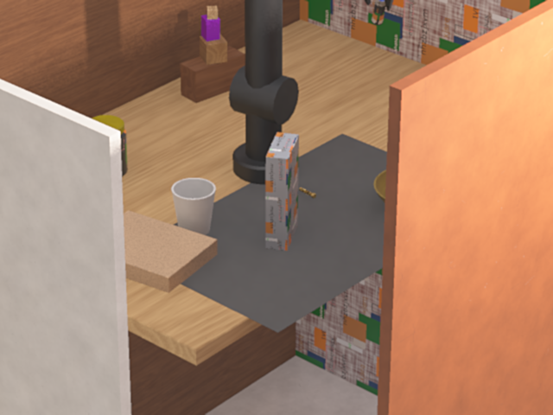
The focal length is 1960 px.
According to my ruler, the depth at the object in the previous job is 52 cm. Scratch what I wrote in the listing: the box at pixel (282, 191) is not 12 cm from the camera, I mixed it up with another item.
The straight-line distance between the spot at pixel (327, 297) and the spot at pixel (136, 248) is 32 cm.
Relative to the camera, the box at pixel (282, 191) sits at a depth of 317 cm.
